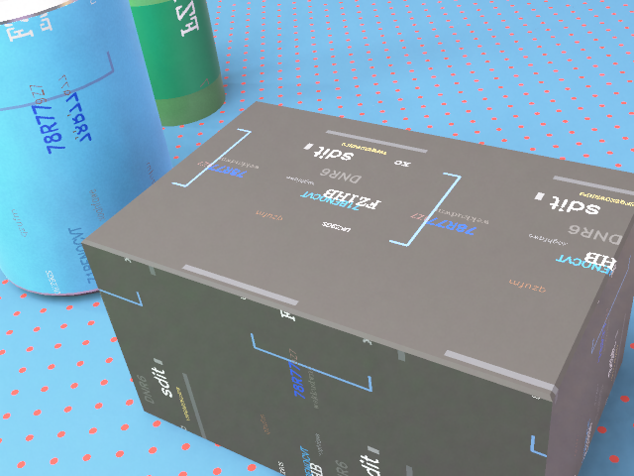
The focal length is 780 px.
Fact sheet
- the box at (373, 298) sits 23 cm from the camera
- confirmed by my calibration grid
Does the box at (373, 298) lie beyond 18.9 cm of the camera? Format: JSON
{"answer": true}
